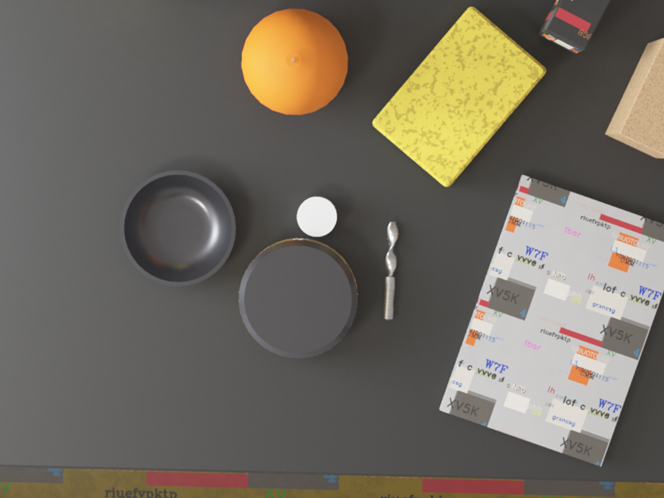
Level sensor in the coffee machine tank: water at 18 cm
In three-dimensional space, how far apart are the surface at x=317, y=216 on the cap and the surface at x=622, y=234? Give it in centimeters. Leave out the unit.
22

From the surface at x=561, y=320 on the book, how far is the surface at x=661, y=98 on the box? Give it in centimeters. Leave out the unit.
19

